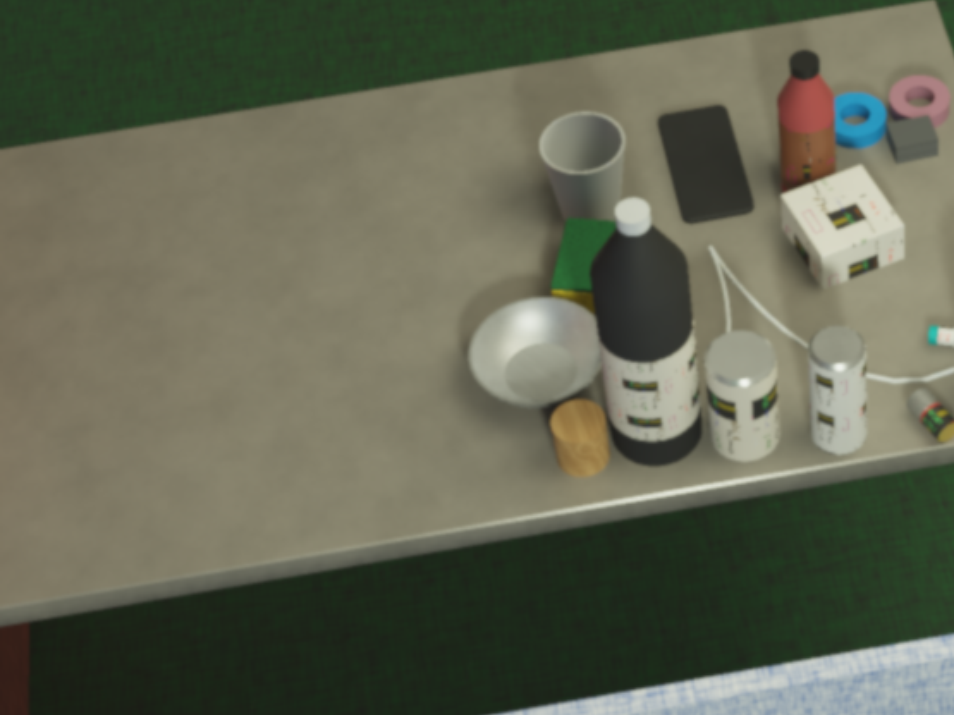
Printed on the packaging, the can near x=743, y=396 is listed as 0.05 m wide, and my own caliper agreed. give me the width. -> 0.05 m
